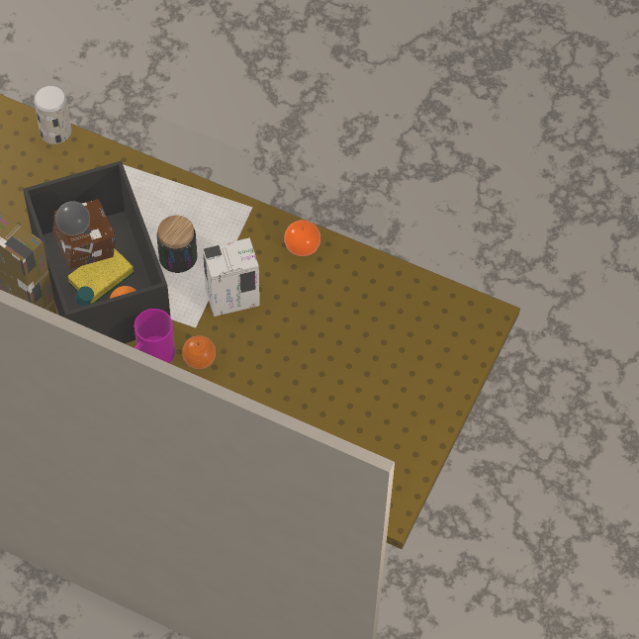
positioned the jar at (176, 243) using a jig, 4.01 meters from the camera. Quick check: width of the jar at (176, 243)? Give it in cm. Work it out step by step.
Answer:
Depth = 401.0 cm (as stated)
Edges: (157, 246), (196, 242)
Apparent size = sqrt((196 - 157)^2 + (246 - 242)^2) = 39 px
Focal length ≈ 2050 px
Actual size = depth * apparent size / focal length = 401.0 * 39 / 2050 = 7.6 cm
